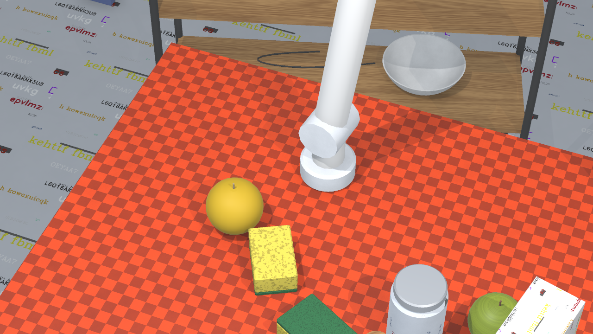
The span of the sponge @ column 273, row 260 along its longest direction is 0.3 feet.
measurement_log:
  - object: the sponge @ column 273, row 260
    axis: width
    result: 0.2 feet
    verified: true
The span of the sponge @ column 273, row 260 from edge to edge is 0.2 feet.
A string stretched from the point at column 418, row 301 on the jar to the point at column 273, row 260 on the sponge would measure 0.8 feet.
